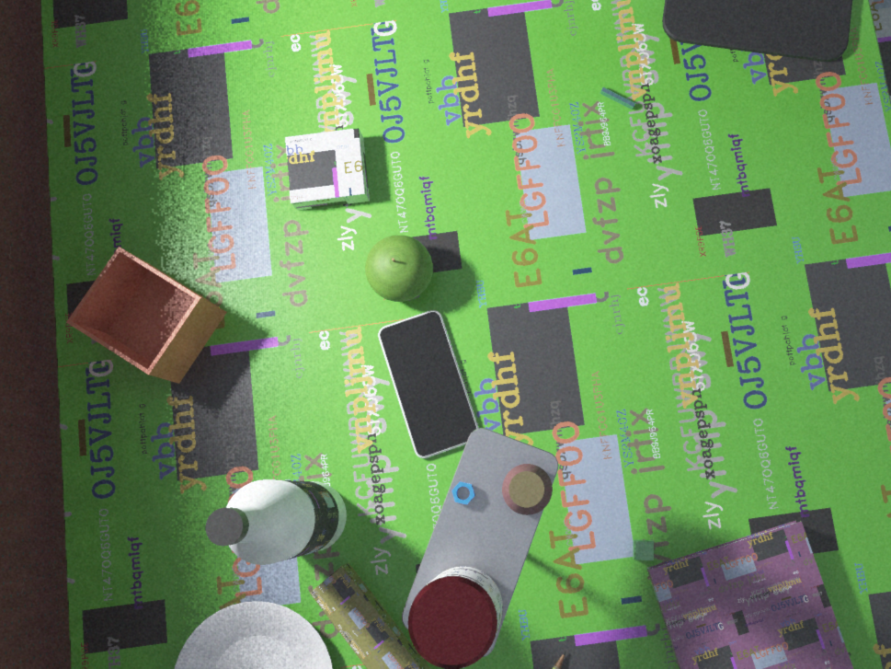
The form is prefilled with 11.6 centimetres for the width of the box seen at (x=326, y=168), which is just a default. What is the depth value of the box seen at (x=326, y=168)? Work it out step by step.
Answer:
True size ≈ 8.8 cm
Opposite edges: (289, 174), (365, 164)
Size in the image = √((365 - 289)² + (174 - 164)²) = 77 px
Focal length ≈ 990 px
Depth = focal length · true size / size in the image = 990 · 8.8 / 77 = 113.1 cm
